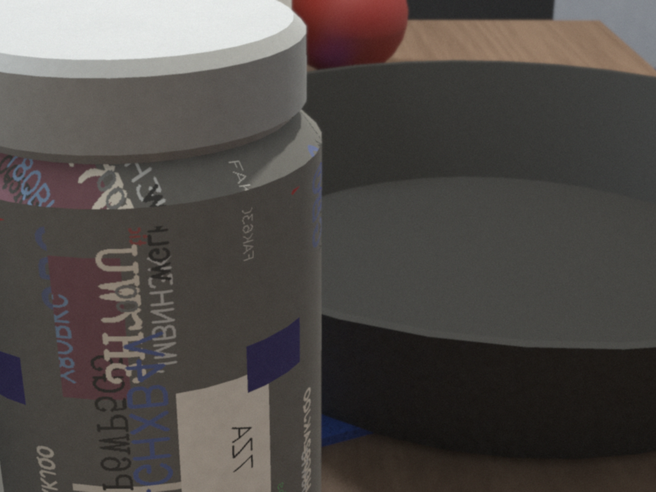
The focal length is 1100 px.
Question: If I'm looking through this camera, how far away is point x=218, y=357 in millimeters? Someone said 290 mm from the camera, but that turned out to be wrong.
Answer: 169 mm

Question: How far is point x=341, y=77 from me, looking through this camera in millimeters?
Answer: 438 mm

